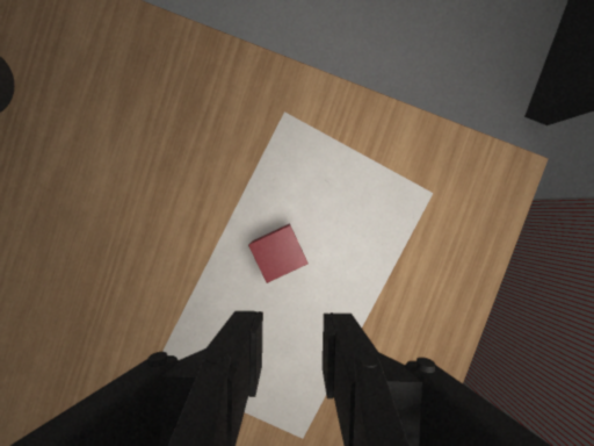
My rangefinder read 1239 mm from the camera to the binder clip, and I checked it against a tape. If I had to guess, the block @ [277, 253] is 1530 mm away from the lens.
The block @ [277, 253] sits 319 mm from the camera.
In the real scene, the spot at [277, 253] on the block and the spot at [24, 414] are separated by 418 mm, point to point.
